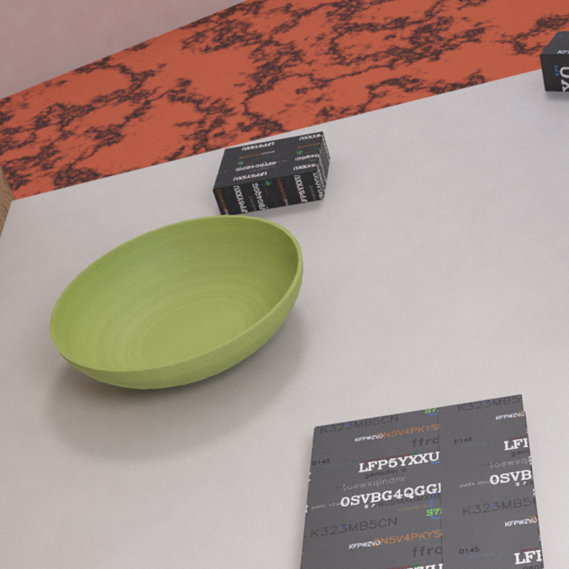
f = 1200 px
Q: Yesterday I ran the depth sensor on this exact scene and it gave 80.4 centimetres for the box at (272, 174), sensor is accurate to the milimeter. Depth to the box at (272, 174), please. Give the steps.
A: Depth ≈ 80.4 cm (given)
Answer: 80.4 cm
